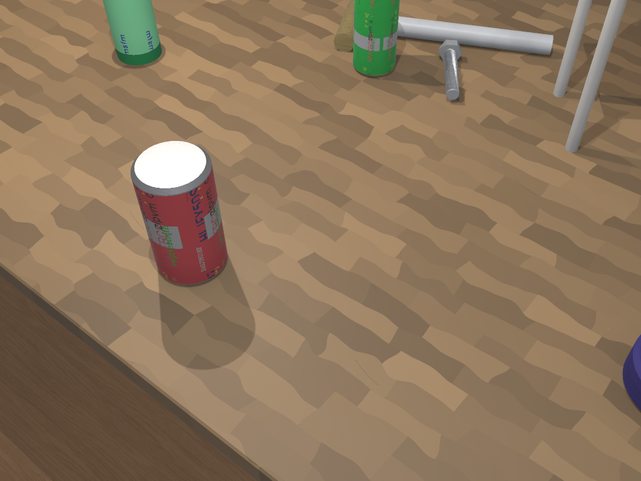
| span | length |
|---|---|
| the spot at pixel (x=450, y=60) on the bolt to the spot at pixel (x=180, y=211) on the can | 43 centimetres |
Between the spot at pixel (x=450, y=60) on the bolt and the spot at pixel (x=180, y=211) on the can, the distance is 43 centimetres.
